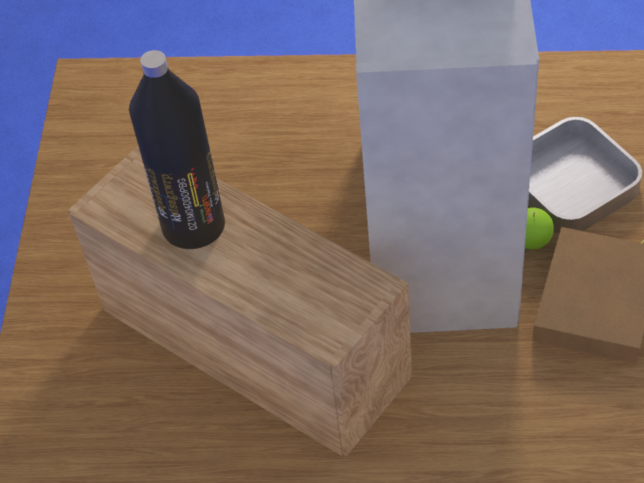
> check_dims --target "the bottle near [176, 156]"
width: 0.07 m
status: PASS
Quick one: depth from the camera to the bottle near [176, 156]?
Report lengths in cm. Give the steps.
True size = 7.0 cm (your figure)
Edge pixels: (142, 158), (208, 140)
Size in pixels = √((208 − 142)² + (158 − 140)²) = 68 px
Focal length ≈ 1340 px
Depth = focal length × true size / size in pixels = 1340 × 7.0 / 68 = 137.9 cm
